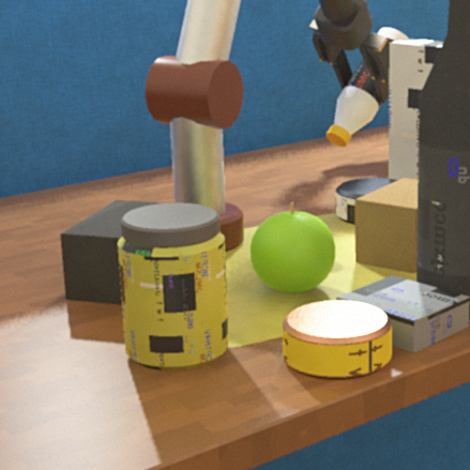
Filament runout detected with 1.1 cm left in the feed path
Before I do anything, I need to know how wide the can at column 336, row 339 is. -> About 8.3 cm.
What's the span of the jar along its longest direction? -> About 13.1 cm.
